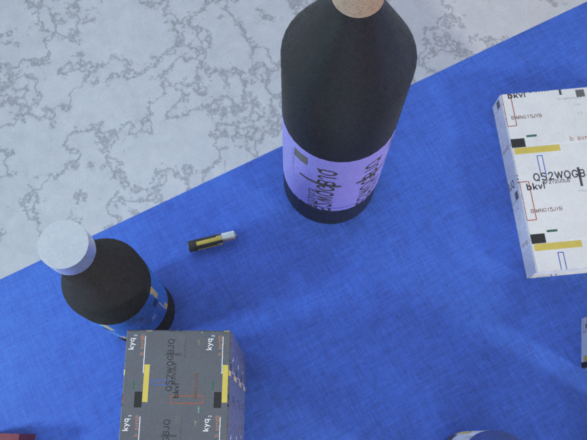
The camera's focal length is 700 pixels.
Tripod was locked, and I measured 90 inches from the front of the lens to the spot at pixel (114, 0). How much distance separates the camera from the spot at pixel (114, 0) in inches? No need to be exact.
90
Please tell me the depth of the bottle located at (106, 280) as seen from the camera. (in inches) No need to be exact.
25
